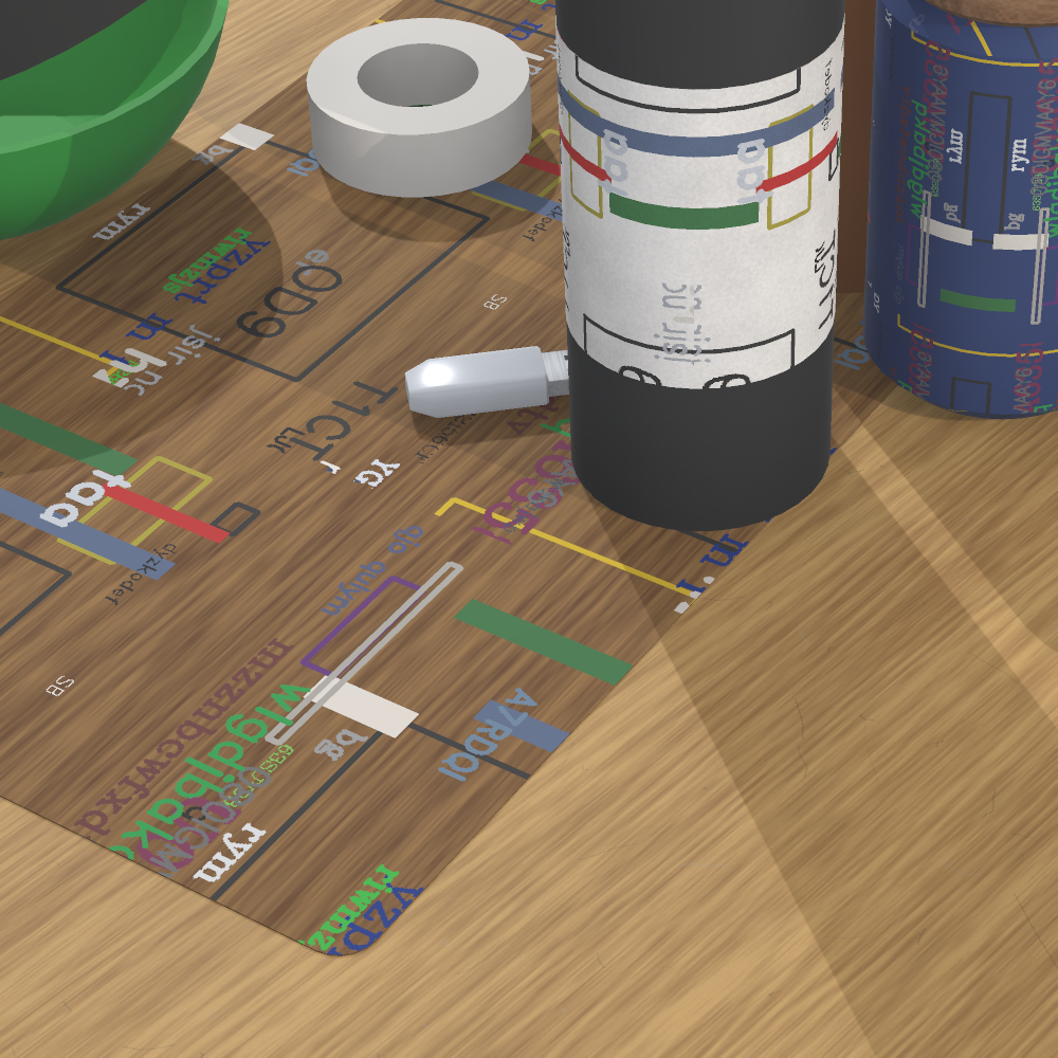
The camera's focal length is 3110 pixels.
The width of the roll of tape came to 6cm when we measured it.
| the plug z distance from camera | 76cm |
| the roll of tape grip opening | 6cm |
